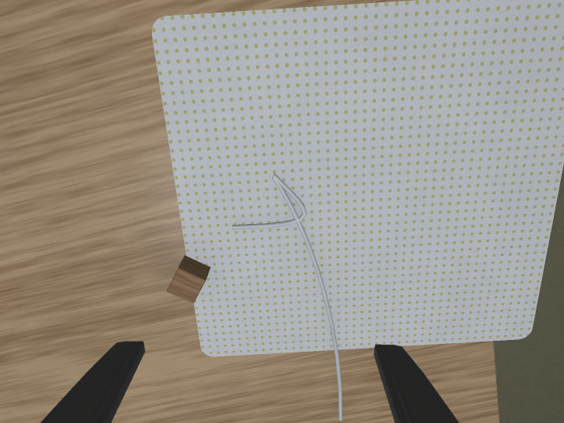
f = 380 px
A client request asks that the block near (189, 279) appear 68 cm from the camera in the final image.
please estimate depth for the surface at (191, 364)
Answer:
41.9 cm
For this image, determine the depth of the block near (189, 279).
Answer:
35.1 cm
